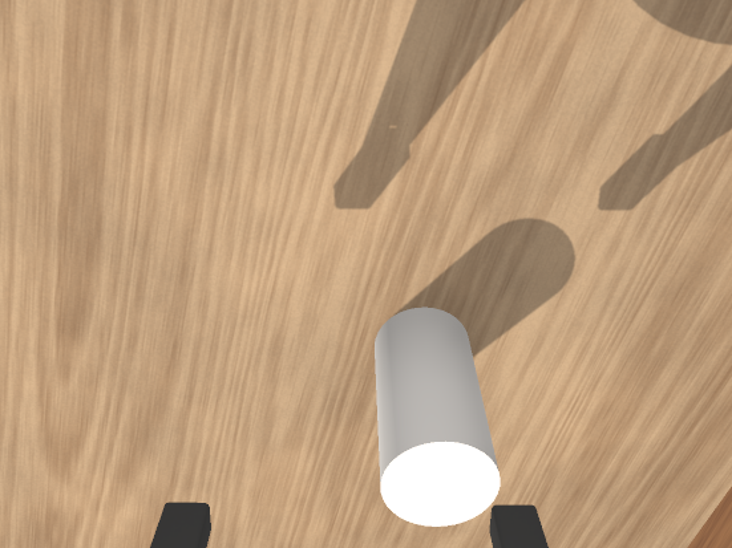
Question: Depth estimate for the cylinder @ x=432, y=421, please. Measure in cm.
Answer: Close to 18cm.

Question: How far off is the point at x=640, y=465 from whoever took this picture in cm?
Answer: The depth is 26cm.

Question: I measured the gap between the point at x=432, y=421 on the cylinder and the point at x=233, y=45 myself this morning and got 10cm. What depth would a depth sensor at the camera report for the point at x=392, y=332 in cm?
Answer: Depth: 21cm.

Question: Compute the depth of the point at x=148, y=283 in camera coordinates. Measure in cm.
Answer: That's 21cm.

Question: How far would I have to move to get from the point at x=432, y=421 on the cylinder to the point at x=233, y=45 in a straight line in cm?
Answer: According to the information above, 10cm.

